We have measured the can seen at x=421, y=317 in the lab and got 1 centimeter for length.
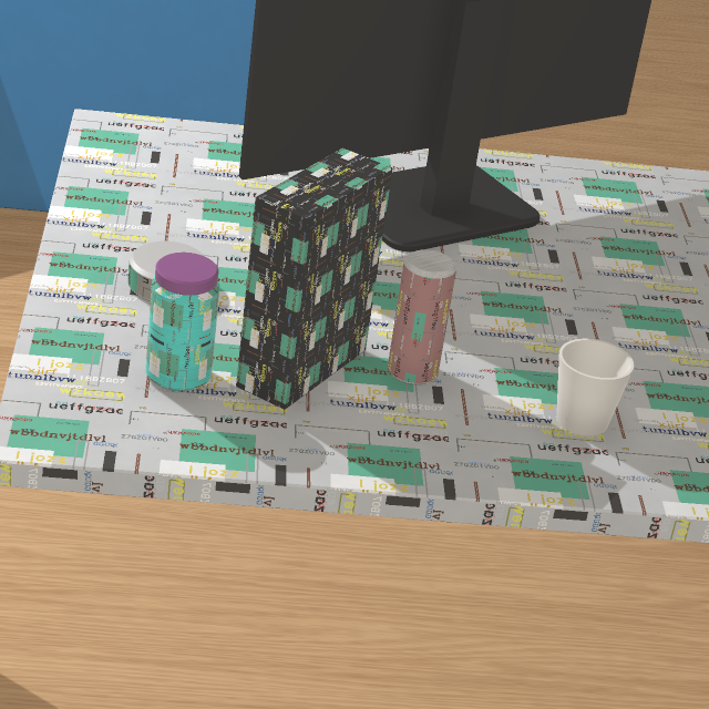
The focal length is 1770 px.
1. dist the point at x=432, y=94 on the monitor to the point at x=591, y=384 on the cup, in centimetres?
48 centimeters
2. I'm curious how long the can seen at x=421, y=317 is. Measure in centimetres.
Roughly 14 centimeters. The 1 centimeter figure must have the wrong number or unit.
